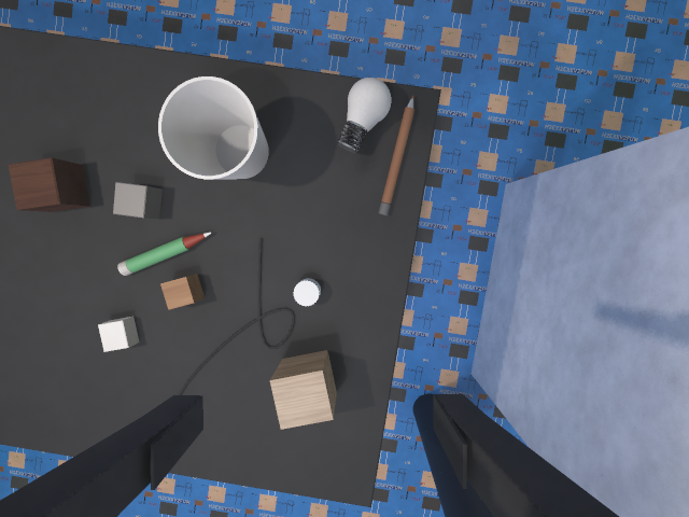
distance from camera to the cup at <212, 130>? approx. 429 mm
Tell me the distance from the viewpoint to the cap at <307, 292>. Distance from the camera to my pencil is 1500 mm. approx. 439 mm
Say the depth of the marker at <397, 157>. approx. 434 mm
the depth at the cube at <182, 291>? approx. 434 mm
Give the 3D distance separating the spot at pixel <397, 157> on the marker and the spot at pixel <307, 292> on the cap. approx. 182 mm
